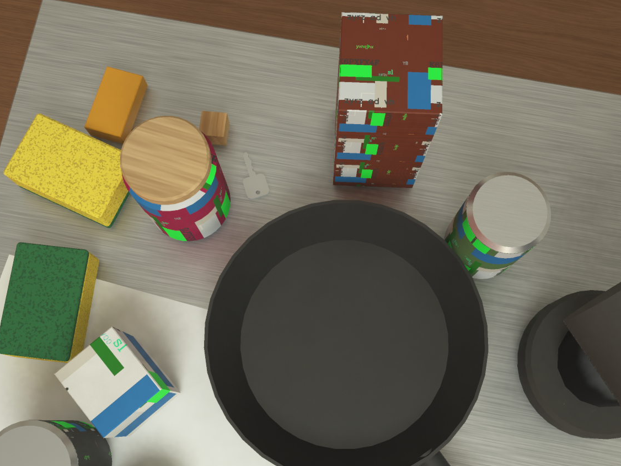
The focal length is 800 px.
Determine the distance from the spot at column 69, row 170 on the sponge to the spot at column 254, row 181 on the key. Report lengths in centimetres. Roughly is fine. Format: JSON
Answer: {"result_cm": 17}
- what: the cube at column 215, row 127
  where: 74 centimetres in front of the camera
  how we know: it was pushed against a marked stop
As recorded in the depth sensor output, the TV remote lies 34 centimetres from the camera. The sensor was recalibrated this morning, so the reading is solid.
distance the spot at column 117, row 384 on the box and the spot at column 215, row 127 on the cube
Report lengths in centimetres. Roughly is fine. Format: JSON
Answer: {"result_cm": 25}
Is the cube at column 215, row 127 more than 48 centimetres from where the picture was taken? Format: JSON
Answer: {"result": true}
